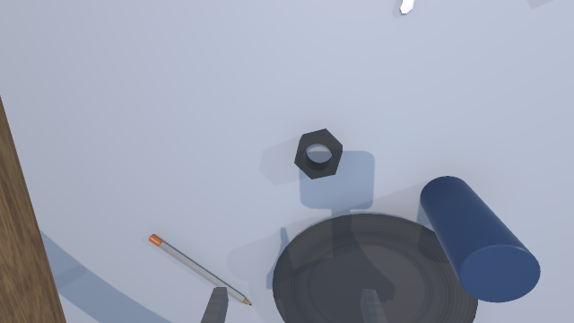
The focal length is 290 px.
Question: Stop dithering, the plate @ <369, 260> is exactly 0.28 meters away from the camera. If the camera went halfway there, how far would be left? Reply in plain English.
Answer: Going by the figure you gave, it's 0.14 meters.

